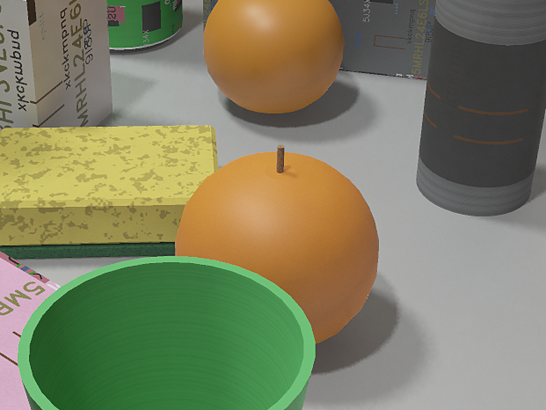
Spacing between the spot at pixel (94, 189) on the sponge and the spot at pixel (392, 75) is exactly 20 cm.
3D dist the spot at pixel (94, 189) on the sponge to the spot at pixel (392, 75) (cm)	20
